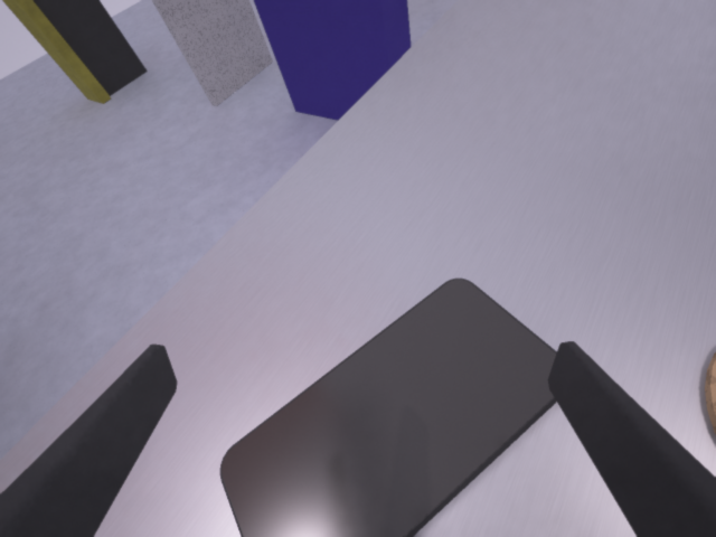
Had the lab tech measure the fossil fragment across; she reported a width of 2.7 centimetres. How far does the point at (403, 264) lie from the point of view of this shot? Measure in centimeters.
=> 21.3 centimetres
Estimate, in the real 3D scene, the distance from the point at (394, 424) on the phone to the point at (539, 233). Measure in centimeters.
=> 13.7 centimetres
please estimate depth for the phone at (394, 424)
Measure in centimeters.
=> 15.4 centimetres
